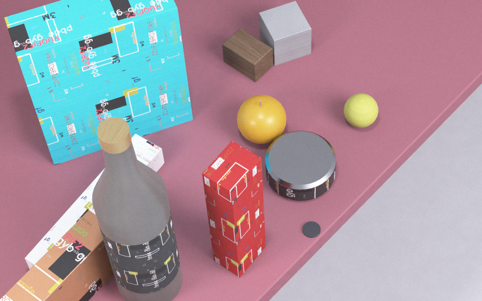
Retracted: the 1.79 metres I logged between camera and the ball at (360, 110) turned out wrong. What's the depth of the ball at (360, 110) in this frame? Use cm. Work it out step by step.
True size ≈ 4.2 cm
Opposite edges: (343, 110), (378, 110)
Size in the image = 378 - 343 = 35 px
Focal length ≈ 1070 px
Distance from the camera = focal length * true size / size in the image = 1070 * 4.2 / 35 = 128.4 cm
